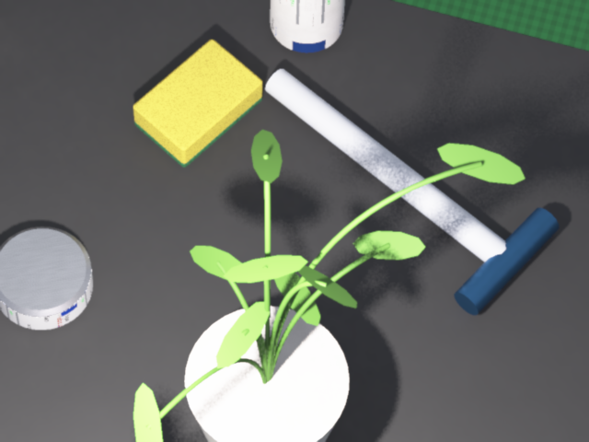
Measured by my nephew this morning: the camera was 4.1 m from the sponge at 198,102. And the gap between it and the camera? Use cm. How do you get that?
Distance = 410.0 cm (given)
So the depth is 410.0 cm.
